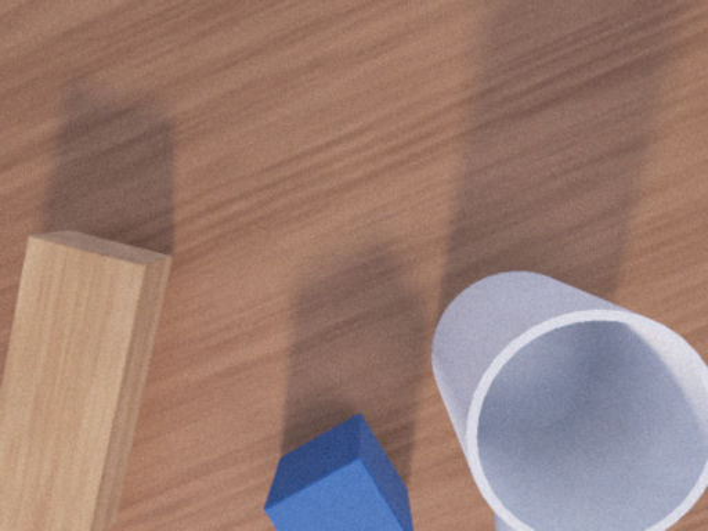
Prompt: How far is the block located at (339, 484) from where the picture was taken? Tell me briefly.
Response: Relative to the camera, the block located at (339, 484) sits at a depth of 203 millimetres.

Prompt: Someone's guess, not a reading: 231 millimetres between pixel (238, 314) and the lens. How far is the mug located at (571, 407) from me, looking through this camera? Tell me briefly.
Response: The camera sees the mug located at (571, 407) at a depth of 238 millimetres.

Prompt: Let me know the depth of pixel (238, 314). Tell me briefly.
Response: The z-distance from the camera to pixel (238, 314) is 240 millimetres.

